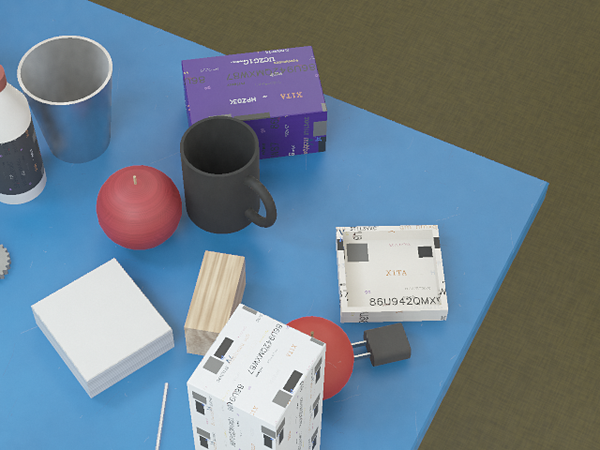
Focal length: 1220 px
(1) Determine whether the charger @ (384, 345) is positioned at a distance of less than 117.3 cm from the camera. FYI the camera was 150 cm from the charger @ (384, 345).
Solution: nope
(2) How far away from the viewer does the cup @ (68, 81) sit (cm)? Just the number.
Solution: 168.8
